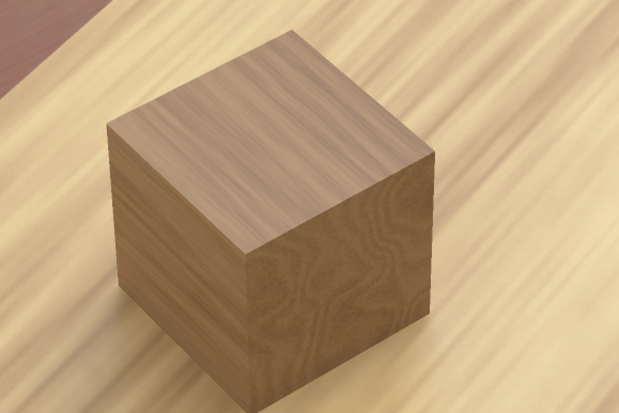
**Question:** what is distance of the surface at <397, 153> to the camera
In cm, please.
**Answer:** approx. 52.8 centimeters

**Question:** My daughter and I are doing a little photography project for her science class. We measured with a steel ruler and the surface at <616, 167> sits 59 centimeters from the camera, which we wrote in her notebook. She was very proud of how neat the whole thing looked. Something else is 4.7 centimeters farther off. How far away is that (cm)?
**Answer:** 63.7 centimeters

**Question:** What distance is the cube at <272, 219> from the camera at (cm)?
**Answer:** approx. 51.6 centimeters

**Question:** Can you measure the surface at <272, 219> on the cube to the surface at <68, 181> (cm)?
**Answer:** approx. 8.4 centimeters

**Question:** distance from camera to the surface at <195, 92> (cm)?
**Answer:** approx. 54.1 centimeters

